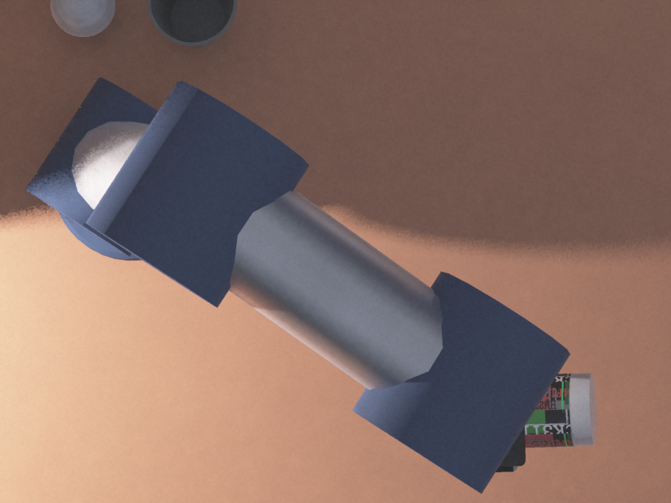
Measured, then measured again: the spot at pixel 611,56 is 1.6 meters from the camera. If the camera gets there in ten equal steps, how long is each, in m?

0.16 meters

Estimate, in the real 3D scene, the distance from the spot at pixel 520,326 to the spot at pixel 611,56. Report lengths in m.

About 0.49 meters

